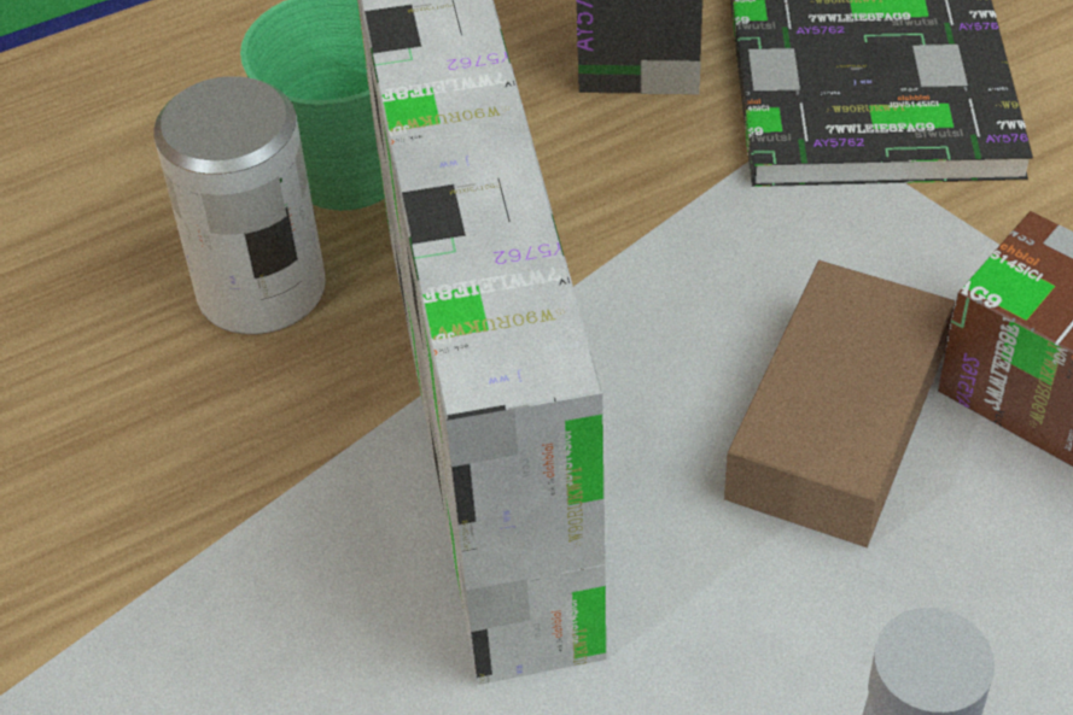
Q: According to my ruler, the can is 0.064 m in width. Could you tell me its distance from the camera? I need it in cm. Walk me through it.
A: Real span = 6.4 cm (given)
Edge pixels: (176, 222), (308, 188)
Span in the image = √((308 − 176)² + (222 − 188)²) = 136 px
Focal length ≈ 1840 px
Distance from the camera = focal length × real span ÷ span in the image = 1840 × 6.4 ÷ 136 = 86.6 cm
